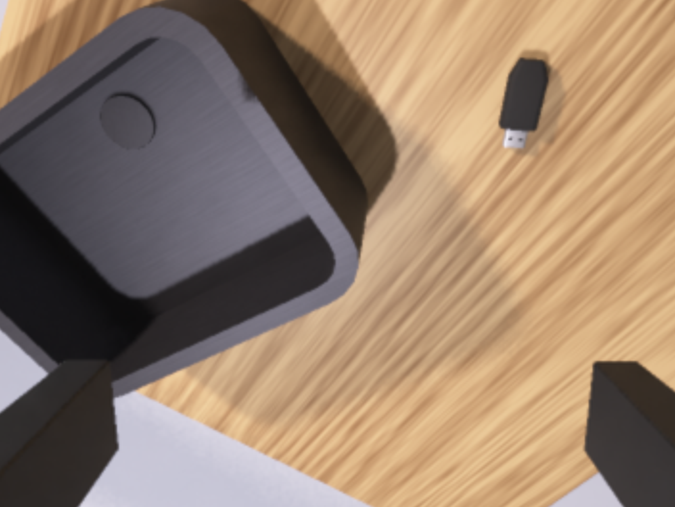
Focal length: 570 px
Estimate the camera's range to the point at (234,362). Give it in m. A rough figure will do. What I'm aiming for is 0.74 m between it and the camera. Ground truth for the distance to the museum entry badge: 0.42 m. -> Depth: 0.28 m.
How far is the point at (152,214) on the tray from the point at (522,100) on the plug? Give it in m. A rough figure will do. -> Straight line: 0.15 m.
